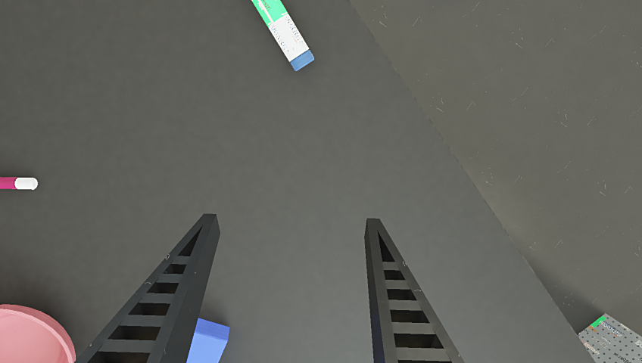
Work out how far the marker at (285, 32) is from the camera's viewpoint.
27.5 cm
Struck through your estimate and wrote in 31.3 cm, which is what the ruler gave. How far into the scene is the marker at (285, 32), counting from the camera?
31.3 cm
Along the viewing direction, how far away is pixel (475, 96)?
136.2 cm
